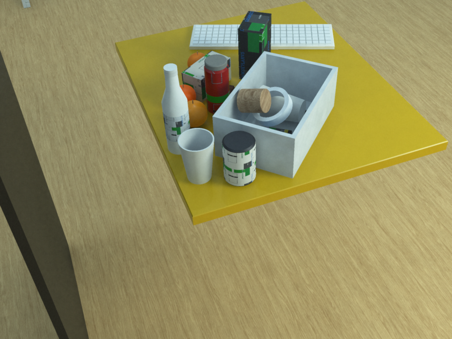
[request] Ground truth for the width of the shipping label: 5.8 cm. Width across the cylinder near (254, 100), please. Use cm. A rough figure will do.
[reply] 6
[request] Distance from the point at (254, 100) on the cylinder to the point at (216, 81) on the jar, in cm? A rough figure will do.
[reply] 14
